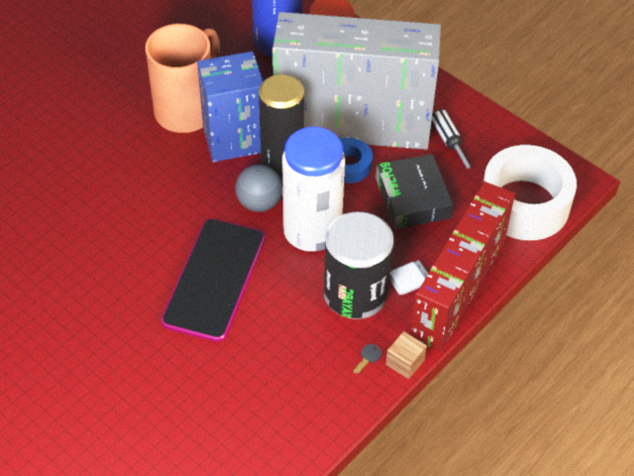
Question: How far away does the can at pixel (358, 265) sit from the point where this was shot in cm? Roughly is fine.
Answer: 132

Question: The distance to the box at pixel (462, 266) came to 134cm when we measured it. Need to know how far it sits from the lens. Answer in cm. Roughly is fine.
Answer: 134

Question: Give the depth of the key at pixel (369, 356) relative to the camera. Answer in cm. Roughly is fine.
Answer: 137

